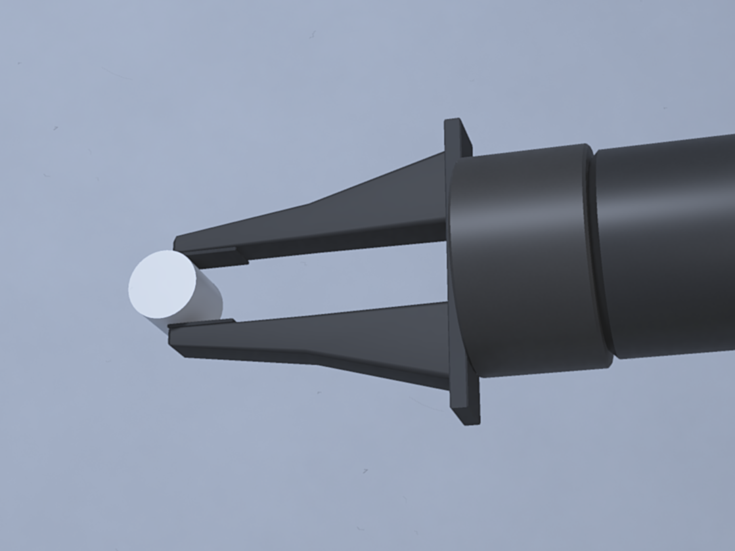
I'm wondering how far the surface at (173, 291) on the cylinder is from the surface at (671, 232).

approximately 6.7 inches

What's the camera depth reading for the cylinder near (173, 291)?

approximately 19.4 inches

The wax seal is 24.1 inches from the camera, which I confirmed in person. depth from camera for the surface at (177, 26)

approximately 33.6 inches

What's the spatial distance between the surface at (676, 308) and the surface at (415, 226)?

approximately 3.7 inches

